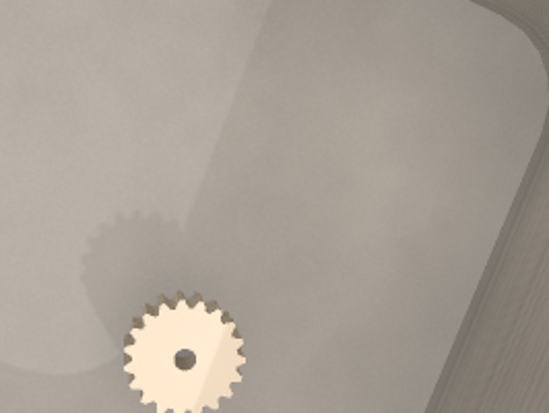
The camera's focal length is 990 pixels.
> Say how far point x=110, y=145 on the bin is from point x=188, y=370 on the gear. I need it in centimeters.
5.8 centimetres
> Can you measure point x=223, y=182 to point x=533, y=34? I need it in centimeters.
8.7 centimetres
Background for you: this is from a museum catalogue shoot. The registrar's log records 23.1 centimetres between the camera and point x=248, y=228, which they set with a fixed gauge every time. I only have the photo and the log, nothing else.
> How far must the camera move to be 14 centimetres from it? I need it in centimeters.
9.1 centimetres
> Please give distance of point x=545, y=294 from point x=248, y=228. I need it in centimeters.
6.9 centimetres
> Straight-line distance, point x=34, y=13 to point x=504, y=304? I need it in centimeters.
12.1 centimetres
